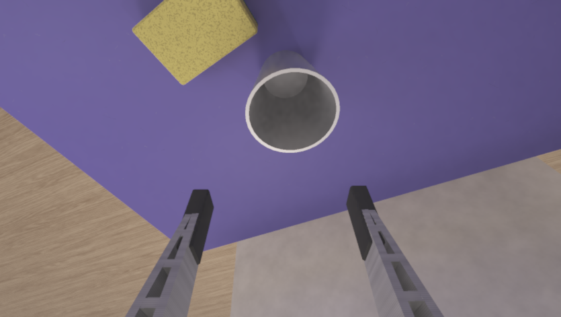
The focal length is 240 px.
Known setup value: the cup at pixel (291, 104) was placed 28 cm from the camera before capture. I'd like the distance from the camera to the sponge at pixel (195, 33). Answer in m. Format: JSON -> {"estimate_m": 0.218}
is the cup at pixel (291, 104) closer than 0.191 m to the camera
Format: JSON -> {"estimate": false}
